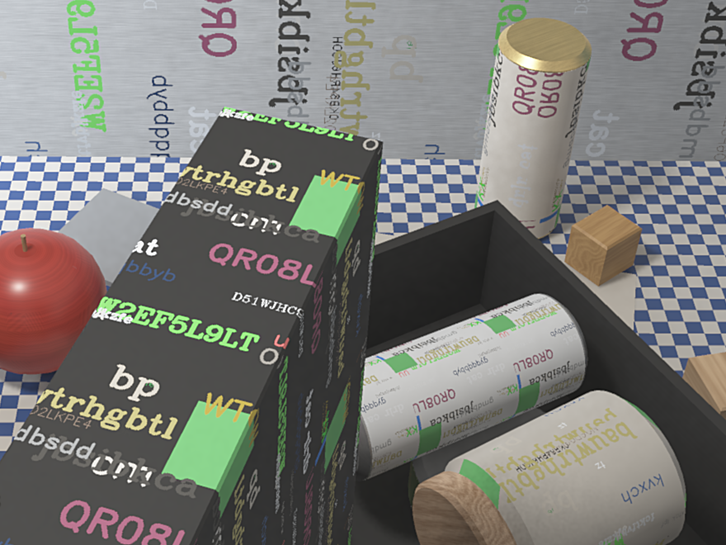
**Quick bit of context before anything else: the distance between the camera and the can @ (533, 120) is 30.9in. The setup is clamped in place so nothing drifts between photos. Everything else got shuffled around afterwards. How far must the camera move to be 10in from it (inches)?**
20.9in

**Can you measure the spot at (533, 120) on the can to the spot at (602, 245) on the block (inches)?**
3.4in

